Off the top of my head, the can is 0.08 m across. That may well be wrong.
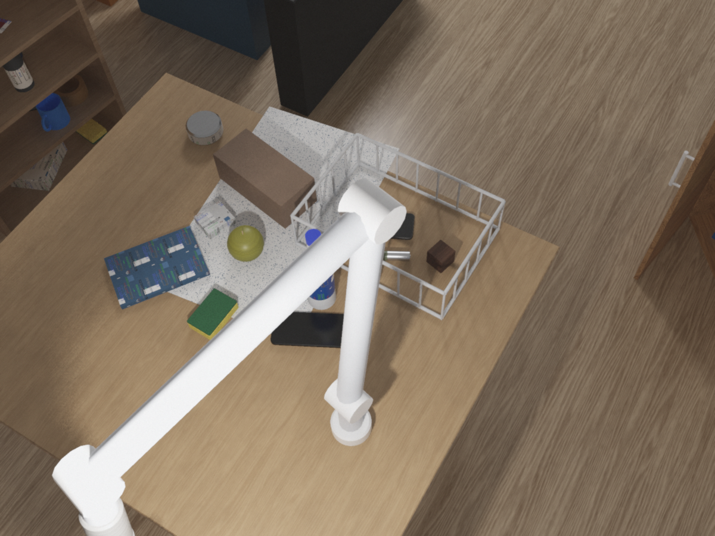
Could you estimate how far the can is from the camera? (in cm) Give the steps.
Physical span ~ 8.2 cm
Endpoints: (188, 133), (221, 122)
Apparent span = sqrt((221 - 188)**2 + (133 - 122)**2) = 35 px
Focal length ~ 800 px
Depth = focal length * physical span / apparent span = 800 * 8.2 / 35 = 187.4 cm
